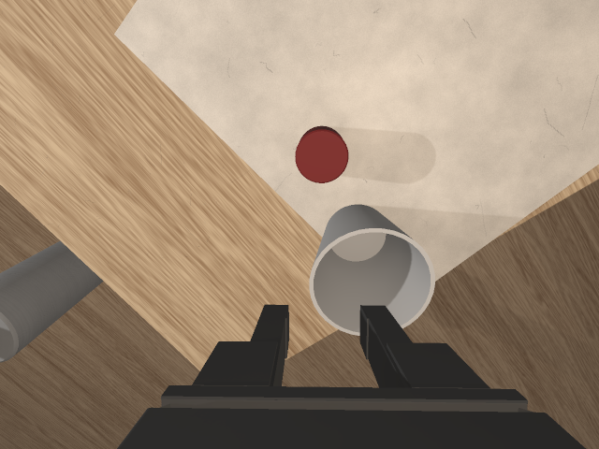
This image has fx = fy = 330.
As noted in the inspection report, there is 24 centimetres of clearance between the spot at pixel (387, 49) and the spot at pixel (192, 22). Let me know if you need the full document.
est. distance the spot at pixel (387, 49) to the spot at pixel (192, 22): 24 centimetres
